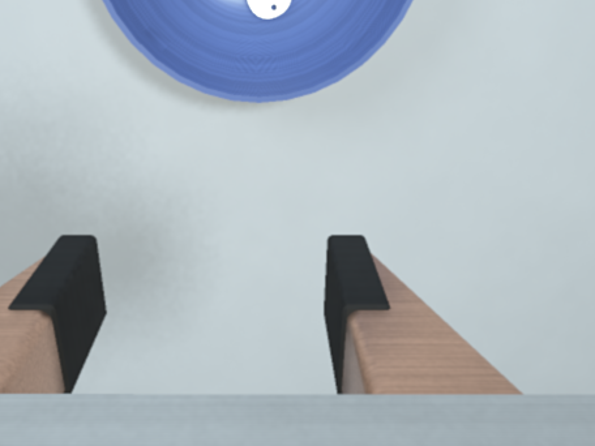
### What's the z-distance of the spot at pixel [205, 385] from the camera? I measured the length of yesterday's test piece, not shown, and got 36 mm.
412 mm

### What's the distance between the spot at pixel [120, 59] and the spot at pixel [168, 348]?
199 mm

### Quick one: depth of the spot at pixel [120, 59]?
315 mm

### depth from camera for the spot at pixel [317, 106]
342 mm

